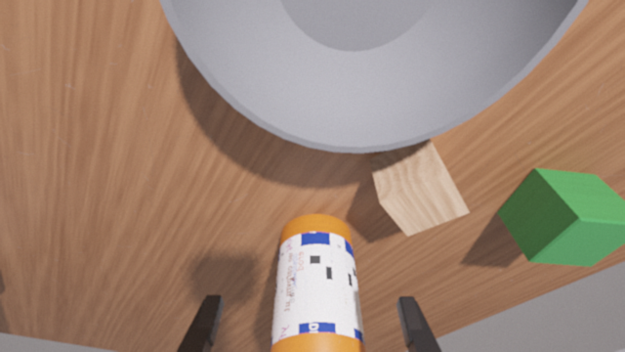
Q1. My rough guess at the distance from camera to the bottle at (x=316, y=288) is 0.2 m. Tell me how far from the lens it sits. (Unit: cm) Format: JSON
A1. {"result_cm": 15.8}

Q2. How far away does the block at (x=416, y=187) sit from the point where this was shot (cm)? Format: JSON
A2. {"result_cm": 13.5}

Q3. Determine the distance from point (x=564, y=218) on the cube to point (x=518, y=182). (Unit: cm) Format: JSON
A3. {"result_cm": 3.5}

